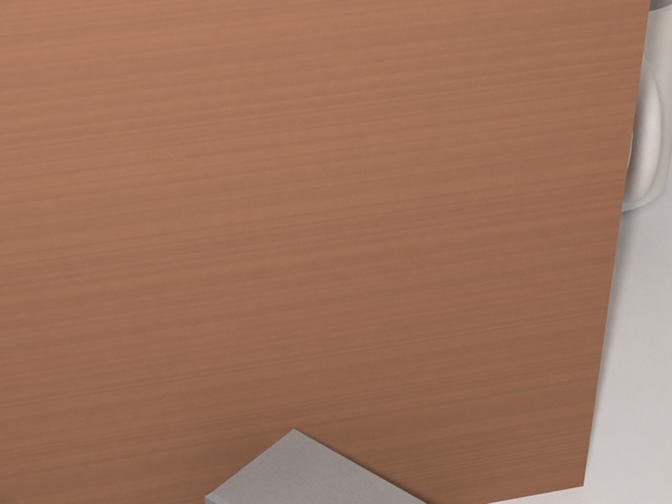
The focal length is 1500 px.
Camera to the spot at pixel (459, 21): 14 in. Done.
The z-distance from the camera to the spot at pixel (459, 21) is 14 in.
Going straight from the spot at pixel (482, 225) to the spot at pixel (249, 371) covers 2.9 in.
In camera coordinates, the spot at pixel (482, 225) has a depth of 15.4 in.
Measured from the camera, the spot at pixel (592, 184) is 15.5 in away.
